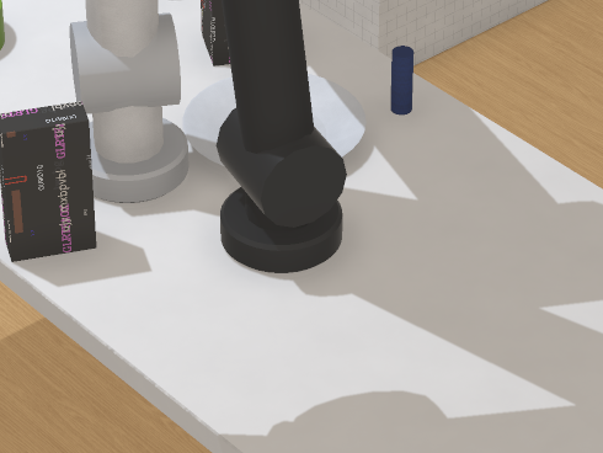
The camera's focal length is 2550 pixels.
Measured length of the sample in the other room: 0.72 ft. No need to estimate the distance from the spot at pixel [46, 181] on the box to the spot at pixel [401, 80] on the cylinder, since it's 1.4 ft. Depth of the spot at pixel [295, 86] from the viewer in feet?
7.7 ft.
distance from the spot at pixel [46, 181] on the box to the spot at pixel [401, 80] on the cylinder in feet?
1.4 ft.
